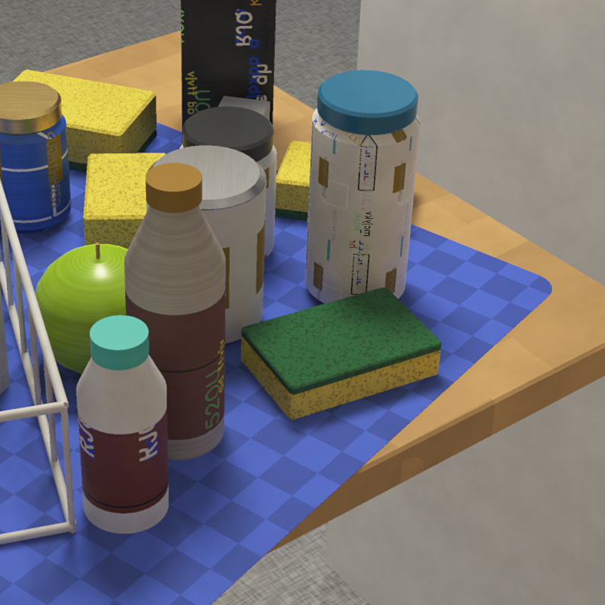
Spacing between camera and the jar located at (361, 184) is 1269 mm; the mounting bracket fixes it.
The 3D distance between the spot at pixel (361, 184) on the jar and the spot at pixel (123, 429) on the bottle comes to 336 mm.
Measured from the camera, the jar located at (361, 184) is 1269 mm away.
